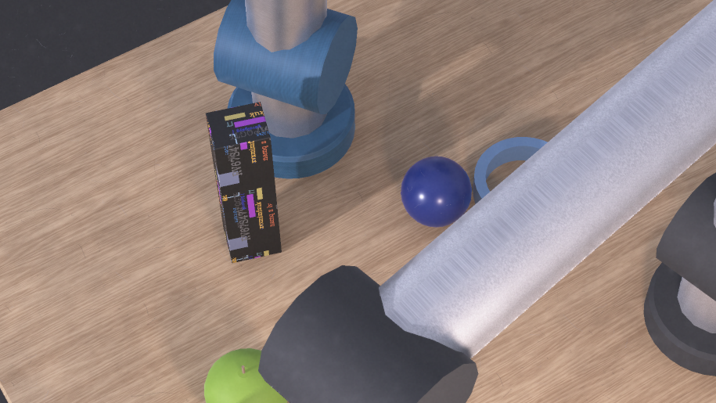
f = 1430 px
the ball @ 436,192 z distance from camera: 1.3 m
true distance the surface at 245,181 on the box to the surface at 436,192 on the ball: 0.2 m
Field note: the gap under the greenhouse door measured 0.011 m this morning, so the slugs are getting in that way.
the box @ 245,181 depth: 1.2 m
